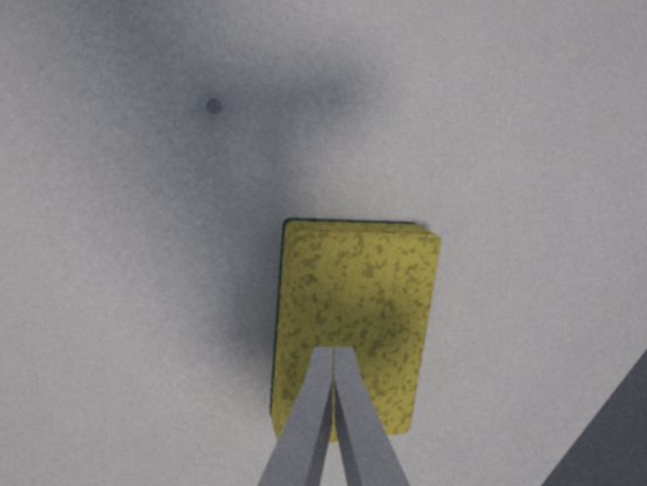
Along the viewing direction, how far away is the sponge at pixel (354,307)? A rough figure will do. The sponge at pixel (354,307) sits about 0.22 m away.
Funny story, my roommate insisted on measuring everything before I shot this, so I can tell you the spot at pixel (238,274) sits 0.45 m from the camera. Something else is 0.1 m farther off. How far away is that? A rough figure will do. That would be 0.55 m.
